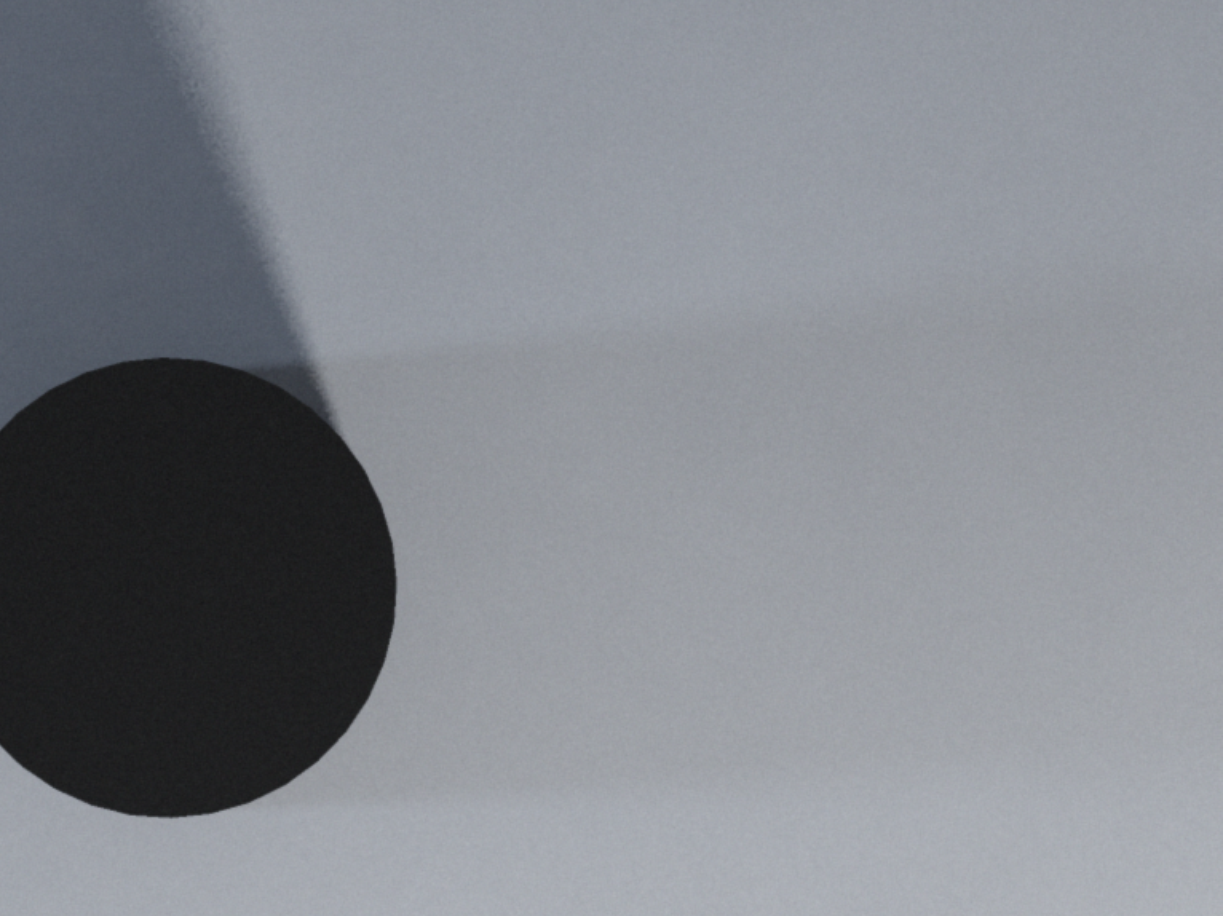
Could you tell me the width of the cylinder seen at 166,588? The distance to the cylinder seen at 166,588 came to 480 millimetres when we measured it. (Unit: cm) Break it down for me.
Distance ~ 48.0 cm (your figure)
Edges: (4, 750), (328, 426)
Size in the image = sqrt((328 - 4)**2 + (750 - 426)**2) = 458 px
Focal length ~ 4700 px
Physical size = distance * size in the image / focal length = 48.0 * 458 / 4700 = 4.7 cm
